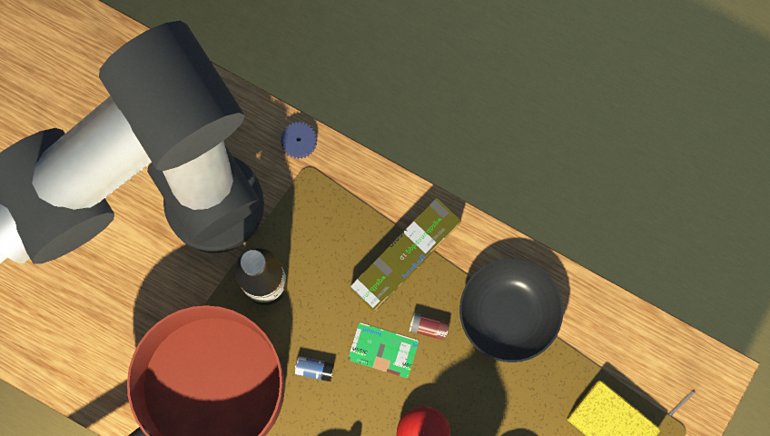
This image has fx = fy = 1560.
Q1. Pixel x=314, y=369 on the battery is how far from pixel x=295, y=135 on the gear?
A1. About 0.32 meters, straight-line.

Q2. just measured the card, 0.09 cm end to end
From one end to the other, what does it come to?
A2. About 0.09 meters, going by the photo. Is 0.09 cm a typo?

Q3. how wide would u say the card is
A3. 0.05 meters

